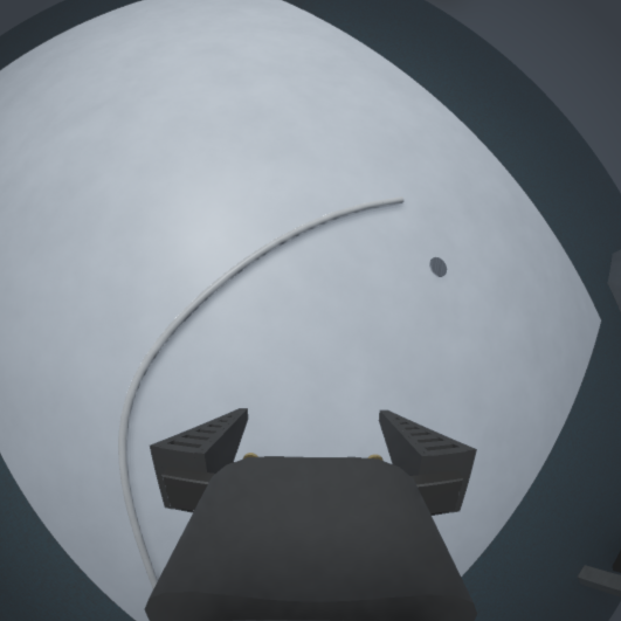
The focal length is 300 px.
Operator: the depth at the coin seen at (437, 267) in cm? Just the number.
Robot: 26.7
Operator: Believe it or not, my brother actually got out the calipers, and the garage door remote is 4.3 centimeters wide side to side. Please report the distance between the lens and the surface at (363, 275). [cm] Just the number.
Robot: 24.8
